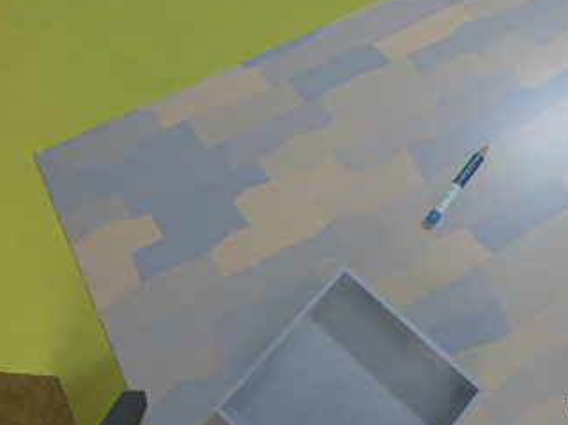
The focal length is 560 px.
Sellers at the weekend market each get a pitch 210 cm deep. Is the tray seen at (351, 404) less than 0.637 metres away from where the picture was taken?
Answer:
Yes.
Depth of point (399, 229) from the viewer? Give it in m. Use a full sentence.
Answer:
Relative to the camera, point (399, 229) sits at a depth of 0.487 metres.
